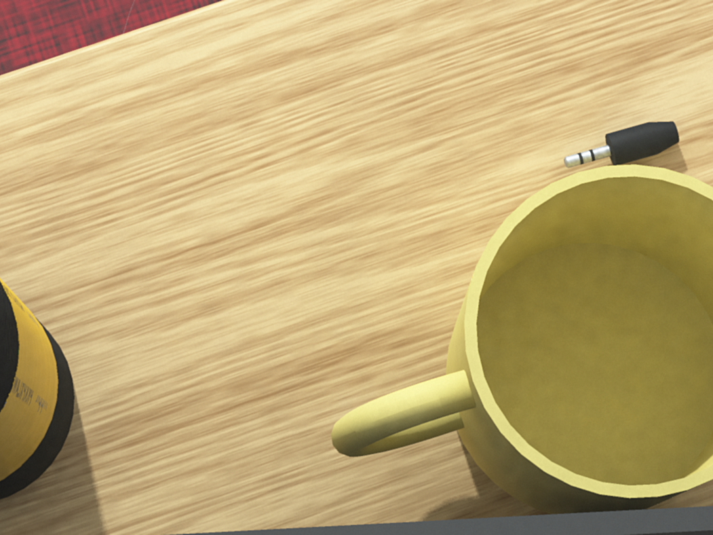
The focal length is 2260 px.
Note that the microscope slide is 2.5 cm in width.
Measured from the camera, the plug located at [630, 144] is 65.8 cm away.
